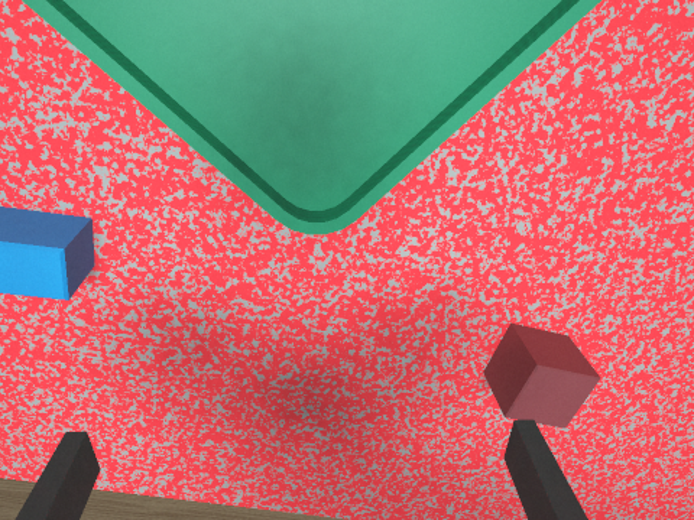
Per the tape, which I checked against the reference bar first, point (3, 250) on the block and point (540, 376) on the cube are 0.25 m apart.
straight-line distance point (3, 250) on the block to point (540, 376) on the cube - 0.25 m
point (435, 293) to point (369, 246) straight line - 0.047 m
